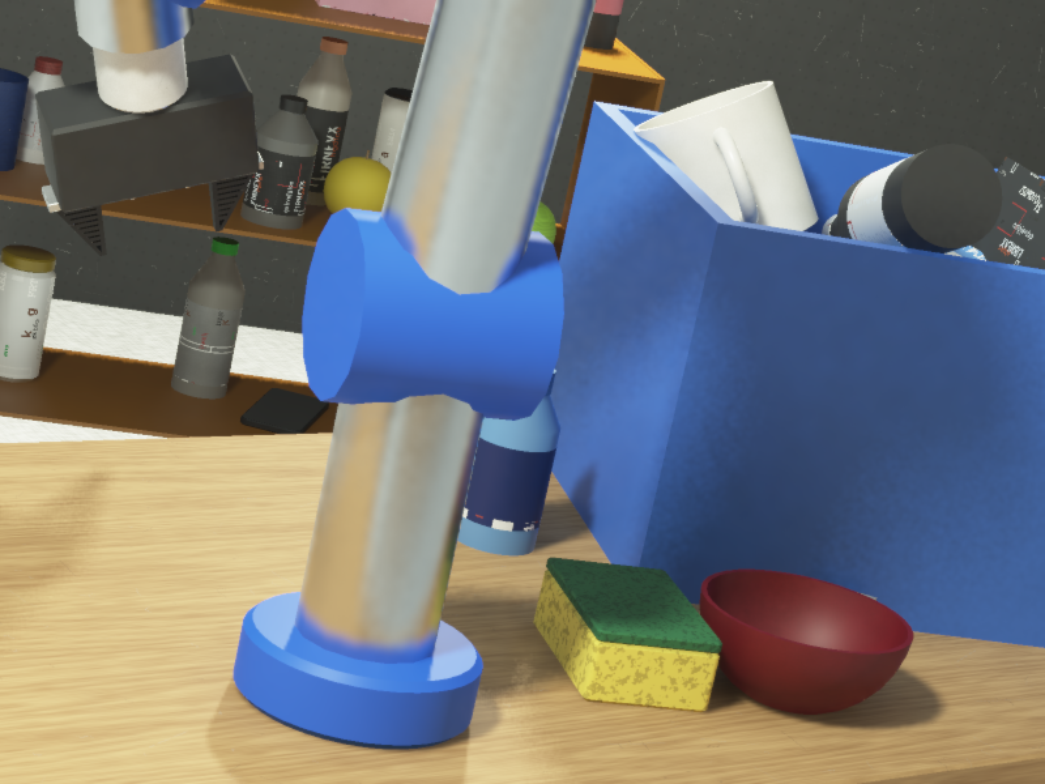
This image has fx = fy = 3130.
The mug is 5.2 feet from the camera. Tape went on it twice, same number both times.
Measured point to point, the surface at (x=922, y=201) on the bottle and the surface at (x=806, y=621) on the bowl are 0.7 feet apart.
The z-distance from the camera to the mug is 5.2 feet.
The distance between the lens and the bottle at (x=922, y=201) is 5 feet.
